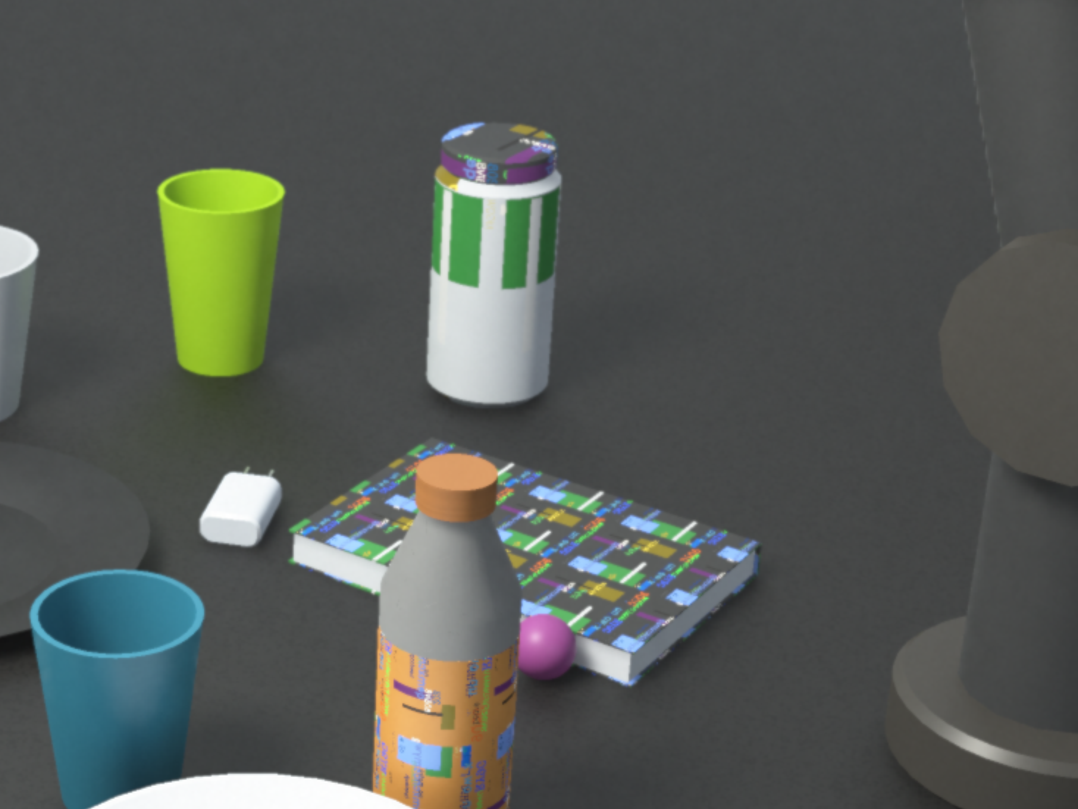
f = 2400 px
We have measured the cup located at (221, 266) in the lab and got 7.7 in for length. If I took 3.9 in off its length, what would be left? Going by the figure you gave, it's 3.8 in.
